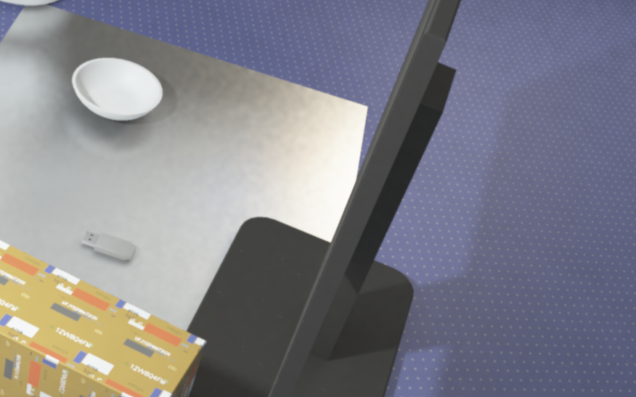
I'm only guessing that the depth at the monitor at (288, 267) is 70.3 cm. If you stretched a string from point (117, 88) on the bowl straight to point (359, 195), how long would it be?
Around 67.4 cm, point to point.

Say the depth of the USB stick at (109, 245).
Approximately 85.9 cm.

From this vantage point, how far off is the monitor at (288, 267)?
89.4 cm from the camera.

